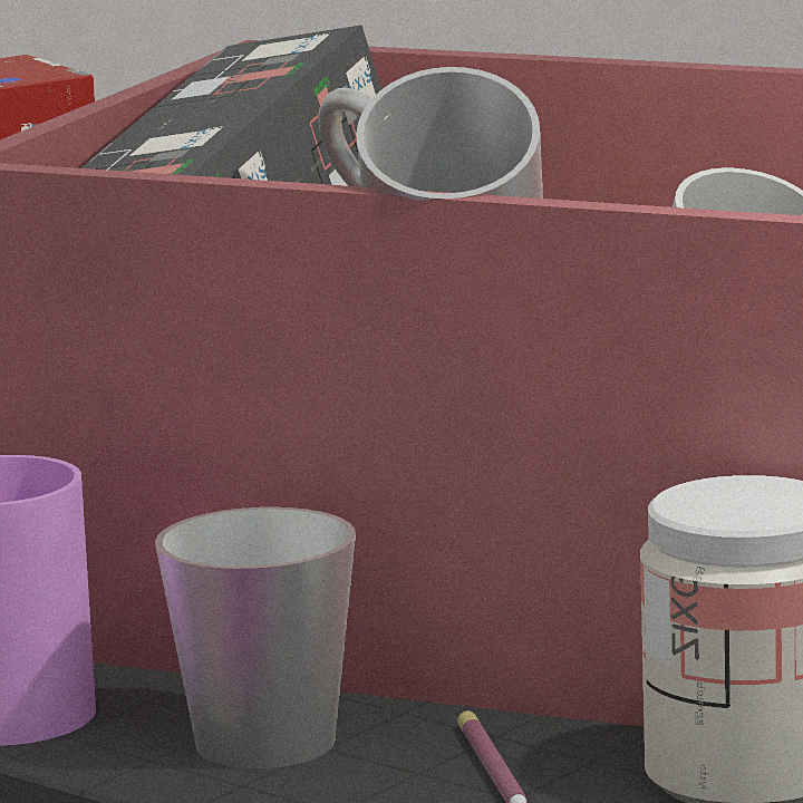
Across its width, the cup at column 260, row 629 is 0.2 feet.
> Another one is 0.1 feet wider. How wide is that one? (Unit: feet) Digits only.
0.3
